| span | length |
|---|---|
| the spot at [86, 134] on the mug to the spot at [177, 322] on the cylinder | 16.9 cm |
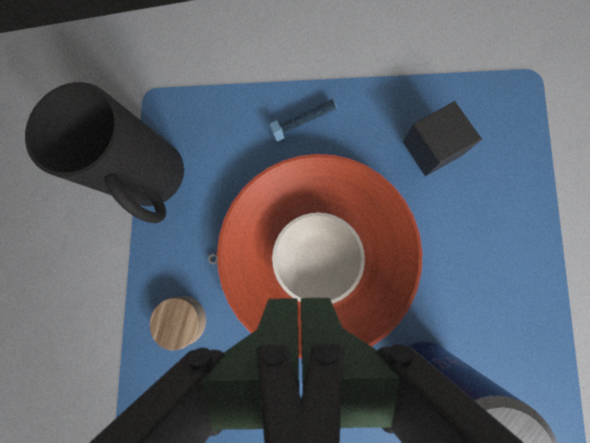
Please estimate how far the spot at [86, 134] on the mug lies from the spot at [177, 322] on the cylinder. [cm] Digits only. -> 16.9
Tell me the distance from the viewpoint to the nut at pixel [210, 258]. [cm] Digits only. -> 28.3
